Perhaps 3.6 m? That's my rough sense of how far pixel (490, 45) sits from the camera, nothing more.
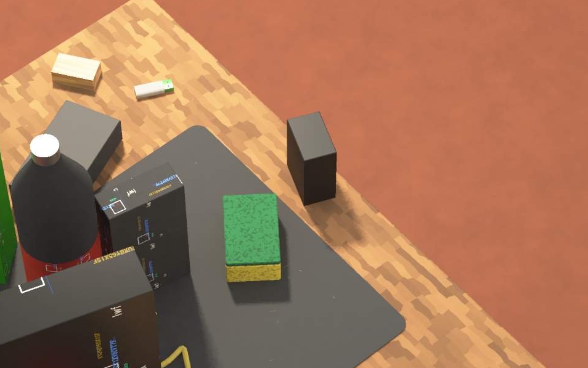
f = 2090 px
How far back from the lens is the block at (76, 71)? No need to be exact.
2.6 m.
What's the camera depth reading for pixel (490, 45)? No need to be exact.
3.5 m.
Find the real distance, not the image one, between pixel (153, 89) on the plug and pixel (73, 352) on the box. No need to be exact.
0.6 m.
